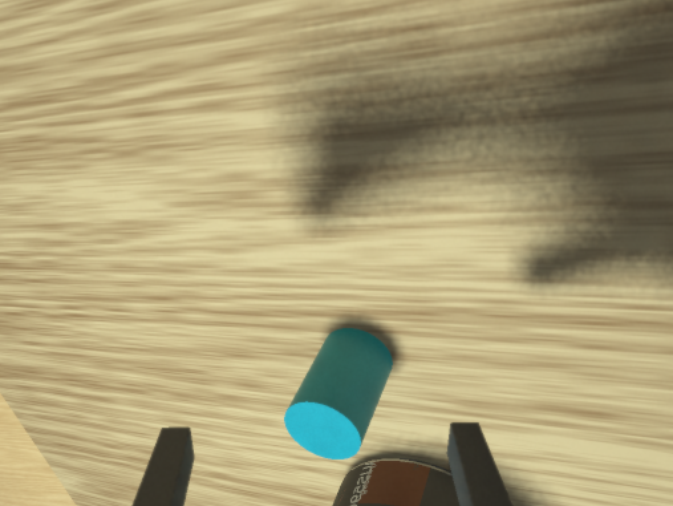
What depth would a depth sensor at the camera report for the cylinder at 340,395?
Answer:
20.6 cm
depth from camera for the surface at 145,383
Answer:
29.9 cm
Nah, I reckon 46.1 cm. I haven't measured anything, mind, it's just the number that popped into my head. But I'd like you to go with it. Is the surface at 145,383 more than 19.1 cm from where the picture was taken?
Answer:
Yes
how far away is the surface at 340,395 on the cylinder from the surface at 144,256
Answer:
9.9 cm
